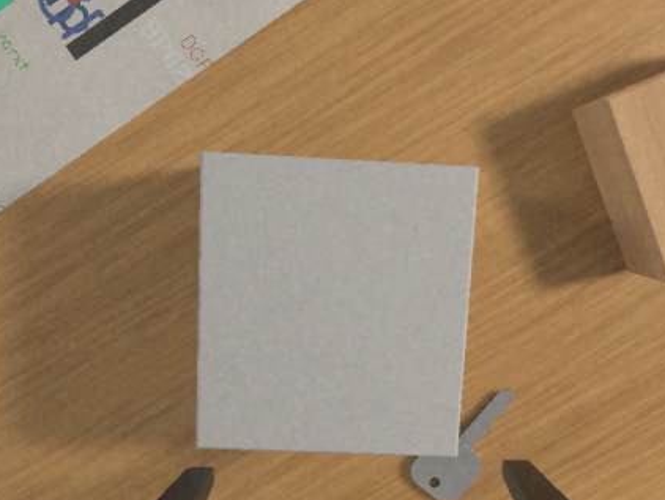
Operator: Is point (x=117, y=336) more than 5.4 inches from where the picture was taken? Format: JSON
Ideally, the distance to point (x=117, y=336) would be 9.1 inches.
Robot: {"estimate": true}
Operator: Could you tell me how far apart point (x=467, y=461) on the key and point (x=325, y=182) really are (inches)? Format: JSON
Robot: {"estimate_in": 4.7}
